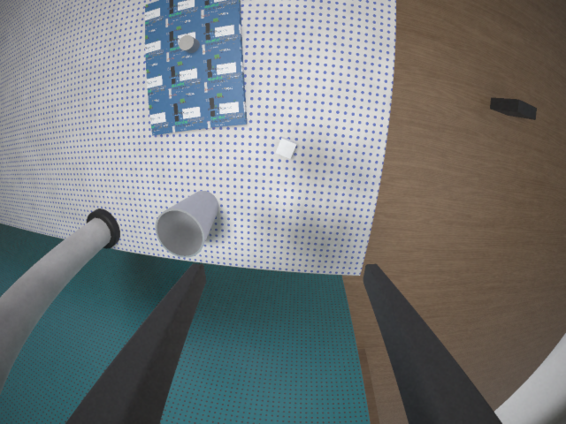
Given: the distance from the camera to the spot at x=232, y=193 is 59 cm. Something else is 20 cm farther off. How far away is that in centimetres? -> 79 cm
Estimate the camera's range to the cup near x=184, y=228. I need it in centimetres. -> 55.3 cm
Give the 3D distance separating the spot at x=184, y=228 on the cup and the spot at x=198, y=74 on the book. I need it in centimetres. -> 33.6 cm
